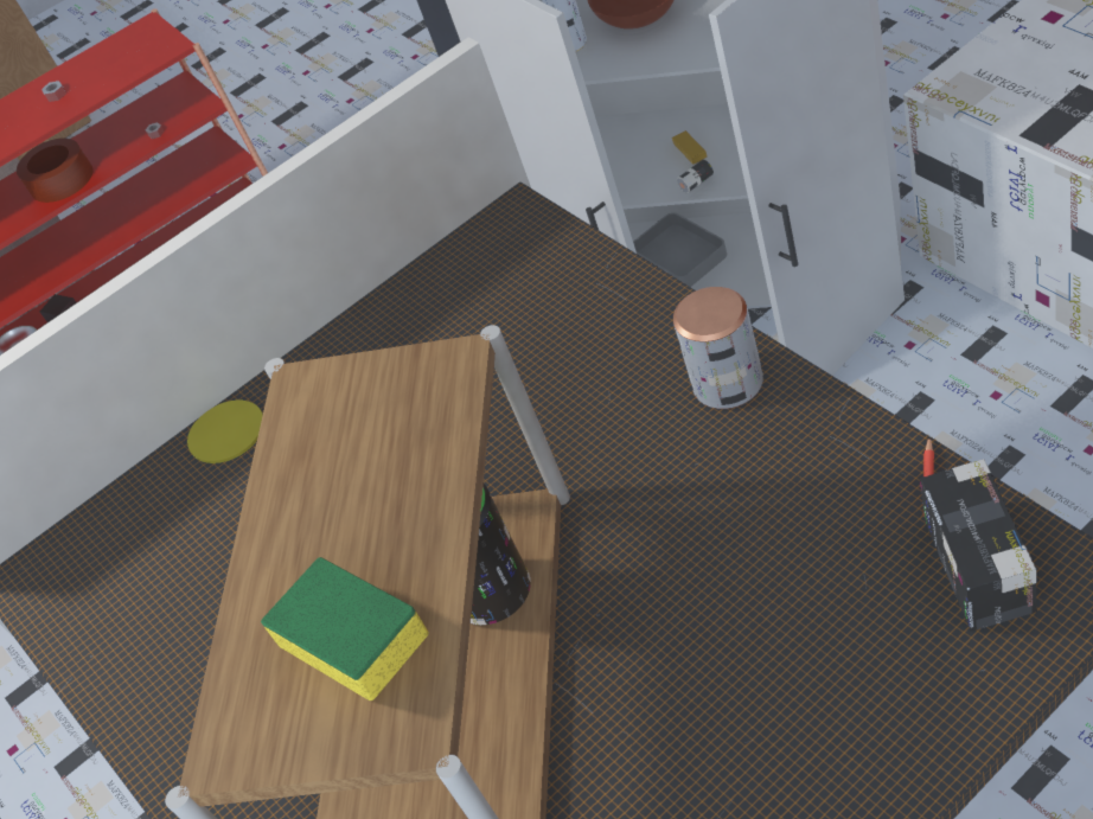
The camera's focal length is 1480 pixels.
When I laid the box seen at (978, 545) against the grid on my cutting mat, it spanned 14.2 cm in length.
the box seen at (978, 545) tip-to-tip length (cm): 14.2
